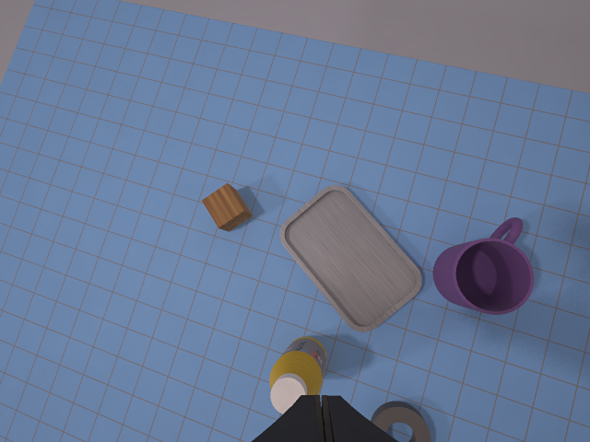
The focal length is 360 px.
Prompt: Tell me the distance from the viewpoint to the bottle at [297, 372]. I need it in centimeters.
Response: Estimated at 32.6 centimeters.

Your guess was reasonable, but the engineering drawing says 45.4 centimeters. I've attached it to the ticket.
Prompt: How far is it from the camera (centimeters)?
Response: That's 45.4 centimeters.

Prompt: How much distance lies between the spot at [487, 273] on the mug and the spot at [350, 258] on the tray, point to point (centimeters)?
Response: I get 22.1 centimeters.

